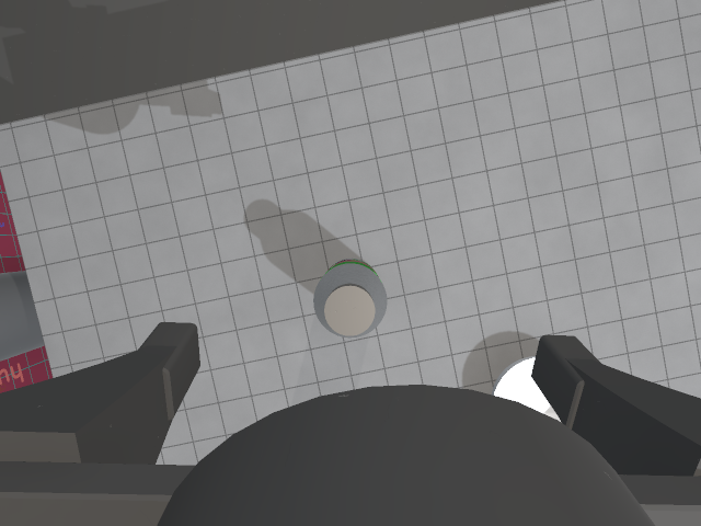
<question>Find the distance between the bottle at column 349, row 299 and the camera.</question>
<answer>261mm.</answer>
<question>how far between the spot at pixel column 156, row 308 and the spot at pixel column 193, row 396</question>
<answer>85mm.</answer>
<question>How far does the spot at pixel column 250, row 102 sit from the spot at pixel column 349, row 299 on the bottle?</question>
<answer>217mm.</answer>
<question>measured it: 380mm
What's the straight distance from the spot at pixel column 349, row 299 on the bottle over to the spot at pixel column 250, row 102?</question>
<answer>380mm.</answer>
